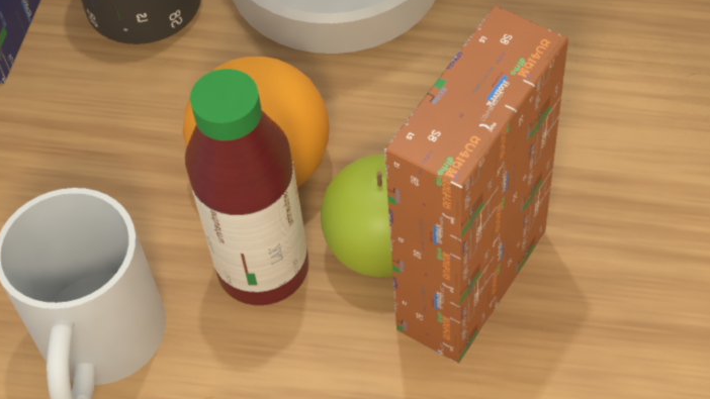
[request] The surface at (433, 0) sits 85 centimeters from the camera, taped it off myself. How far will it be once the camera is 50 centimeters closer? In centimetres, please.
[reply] That would be 35 centimeters.
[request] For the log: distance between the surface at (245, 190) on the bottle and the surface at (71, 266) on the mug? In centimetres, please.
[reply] 14.3 centimeters
